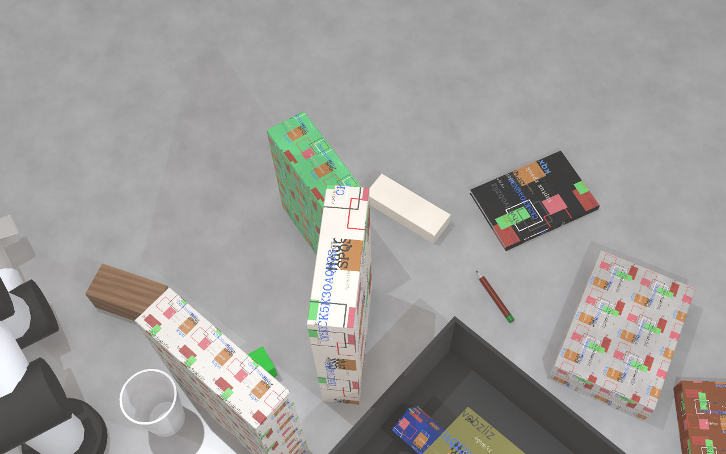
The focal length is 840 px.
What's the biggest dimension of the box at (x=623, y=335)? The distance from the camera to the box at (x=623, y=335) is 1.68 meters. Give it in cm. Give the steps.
Distance = 168.0 cm (given)
Edge pixels: (598, 400), (650, 270)
Apparent size = sqrt((650 - 598)^2 + (400 - 270)^2) = 140 px
Physical size = distance * apparent size / focal length = 168.0 * 140 / 840 = 28.0 cm
